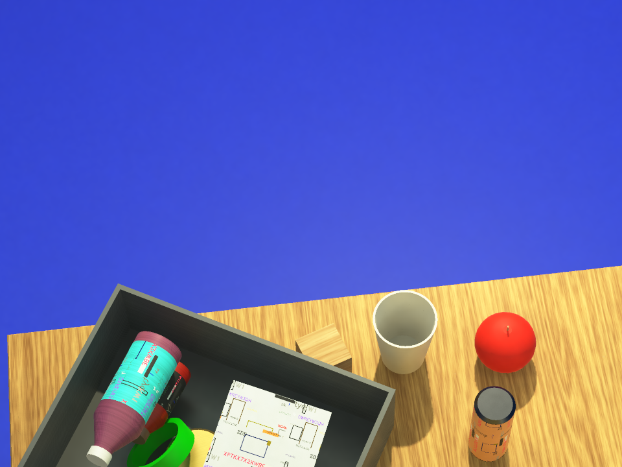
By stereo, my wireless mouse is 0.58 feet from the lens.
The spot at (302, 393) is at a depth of 7.5 feet.
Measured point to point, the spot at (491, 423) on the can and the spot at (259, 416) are 1 foot apart.
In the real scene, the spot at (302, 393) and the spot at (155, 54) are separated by 4.9 feet, point to point.
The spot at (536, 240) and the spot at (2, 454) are 3.7 feet apart.
